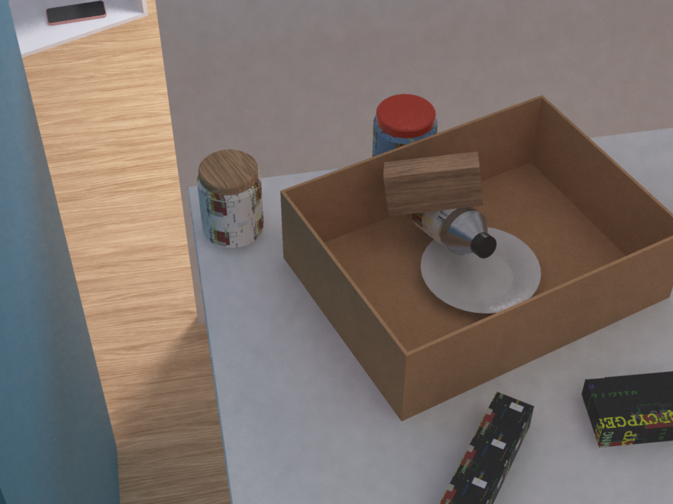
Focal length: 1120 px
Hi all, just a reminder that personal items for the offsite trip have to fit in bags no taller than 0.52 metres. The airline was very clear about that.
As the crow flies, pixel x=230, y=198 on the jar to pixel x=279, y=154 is 0.52 metres.
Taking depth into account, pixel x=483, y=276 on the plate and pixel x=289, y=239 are 0.25 metres apart.
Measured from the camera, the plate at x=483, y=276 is 1.44 metres away.
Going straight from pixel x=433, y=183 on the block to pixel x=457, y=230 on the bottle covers 0.07 metres.
